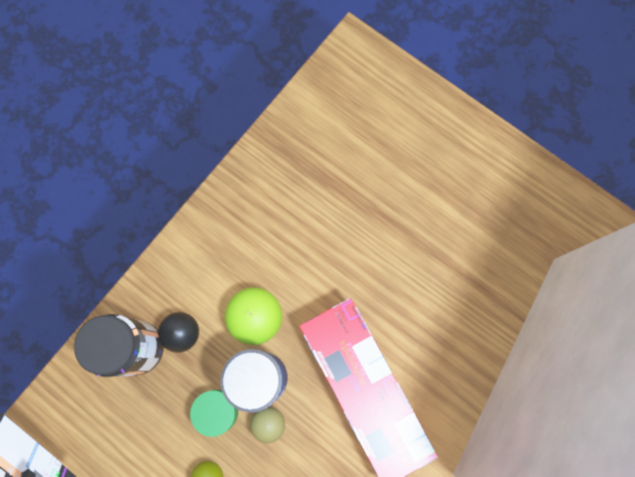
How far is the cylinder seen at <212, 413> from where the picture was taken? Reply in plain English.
It's roughly 712 mm from the lens.
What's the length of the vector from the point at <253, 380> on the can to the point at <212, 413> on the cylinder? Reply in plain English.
It comes to 112 mm.
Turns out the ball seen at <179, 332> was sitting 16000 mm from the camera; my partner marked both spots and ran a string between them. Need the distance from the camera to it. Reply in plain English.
I think there's been a mix-up: it looks like 718 mm, not 16000 mm.
